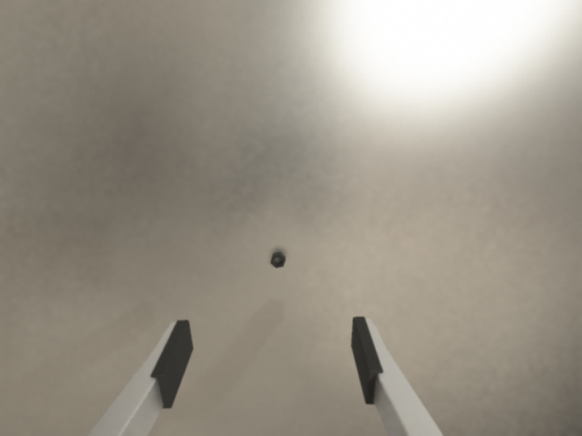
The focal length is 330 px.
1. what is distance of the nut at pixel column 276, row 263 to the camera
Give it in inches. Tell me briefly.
Depth: 9.2 inches.
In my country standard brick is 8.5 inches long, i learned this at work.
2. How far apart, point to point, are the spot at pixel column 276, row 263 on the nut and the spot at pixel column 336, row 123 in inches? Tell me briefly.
Around 4.1 inches, point to point.
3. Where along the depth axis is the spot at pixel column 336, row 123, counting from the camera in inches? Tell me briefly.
8 inches.
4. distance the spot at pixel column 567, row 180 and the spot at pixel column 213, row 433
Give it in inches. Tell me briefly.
I'd say 13.8 inches.
